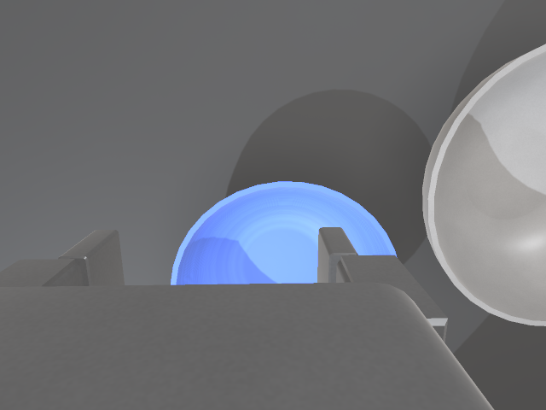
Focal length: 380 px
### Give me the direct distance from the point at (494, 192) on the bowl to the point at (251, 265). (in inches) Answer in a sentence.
The vector from the point at (494, 192) on the bowl to the point at (251, 265) has a length of 6.4 in.

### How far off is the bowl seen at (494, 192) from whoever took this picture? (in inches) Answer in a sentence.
In camera coordinates, the bowl seen at (494, 192) has a depth of 9.5 in.

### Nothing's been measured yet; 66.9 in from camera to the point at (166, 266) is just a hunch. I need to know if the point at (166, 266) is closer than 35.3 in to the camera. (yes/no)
Yes.

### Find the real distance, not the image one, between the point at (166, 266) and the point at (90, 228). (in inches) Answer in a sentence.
The straight-line distance between the point at (166, 266) and the point at (90, 228) is 2.2 in.

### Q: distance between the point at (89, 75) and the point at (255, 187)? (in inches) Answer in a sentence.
The vector from the point at (89, 75) to the point at (255, 187) has a length of 4.8 in.

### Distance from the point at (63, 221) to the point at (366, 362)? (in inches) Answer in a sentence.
The straight-line distance between the point at (366, 362) and the point at (63, 221) is 9.9 in.

